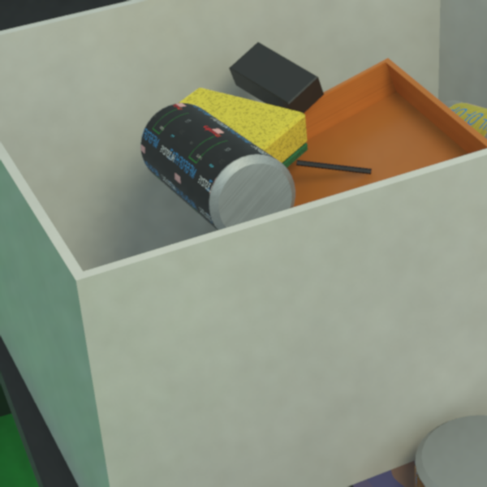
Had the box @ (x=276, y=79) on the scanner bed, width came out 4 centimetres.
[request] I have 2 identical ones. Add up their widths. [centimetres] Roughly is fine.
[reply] 8 centimetres
